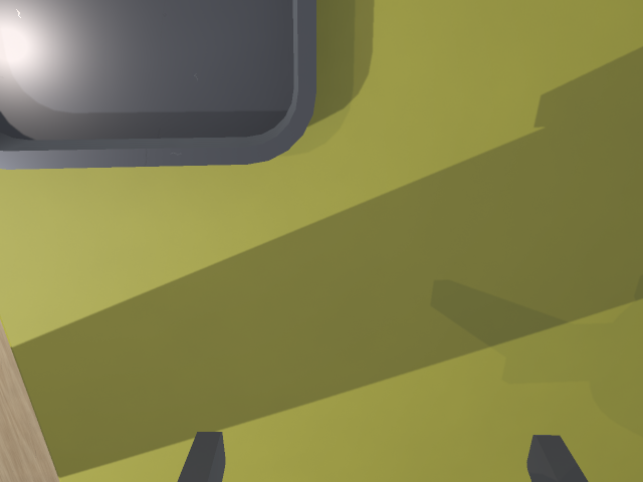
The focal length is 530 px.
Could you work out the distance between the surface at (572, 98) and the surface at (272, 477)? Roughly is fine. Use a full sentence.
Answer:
In the real scene, the surface at (572, 98) and the surface at (272, 477) are separated by 27 cm, point to point.
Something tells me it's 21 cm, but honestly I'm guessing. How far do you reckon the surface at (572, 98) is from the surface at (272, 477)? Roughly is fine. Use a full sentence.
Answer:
The surface at (572, 98) and the surface at (272, 477) are 27 cm apart.
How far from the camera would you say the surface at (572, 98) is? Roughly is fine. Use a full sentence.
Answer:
In camera coordinates, the surface at (572, 98) has a depth of 27 cm.
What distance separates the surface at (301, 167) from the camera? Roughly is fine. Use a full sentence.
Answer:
In camera coordinates, the surface at (301, 167) has a depth of 26 cm.
